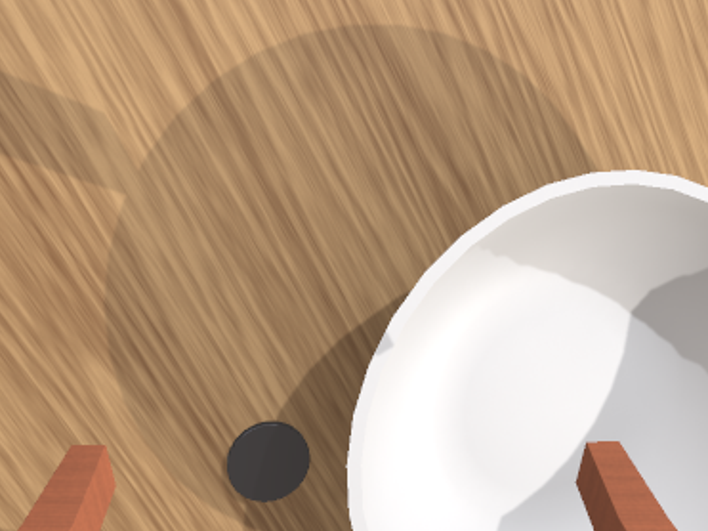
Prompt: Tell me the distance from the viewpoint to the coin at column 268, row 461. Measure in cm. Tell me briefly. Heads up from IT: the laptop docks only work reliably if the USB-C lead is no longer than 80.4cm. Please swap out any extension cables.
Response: Maybe 15.6 centimeters.

